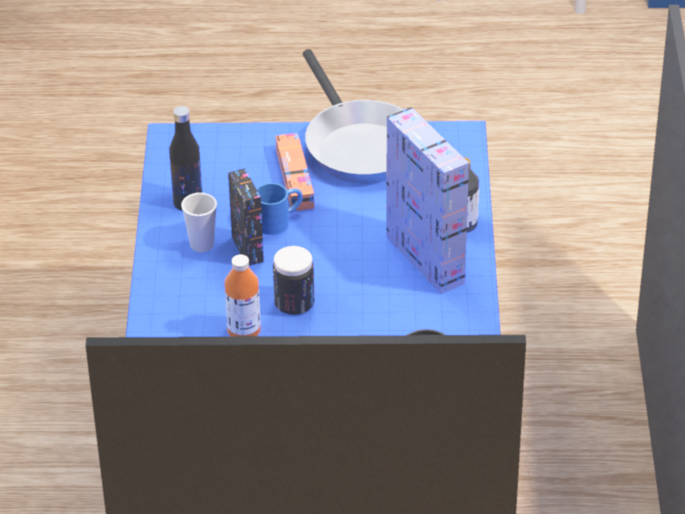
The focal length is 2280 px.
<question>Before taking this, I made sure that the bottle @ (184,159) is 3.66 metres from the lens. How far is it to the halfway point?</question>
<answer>1.83 metres</answer>
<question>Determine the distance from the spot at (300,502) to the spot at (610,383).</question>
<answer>1.02 metres</answer>
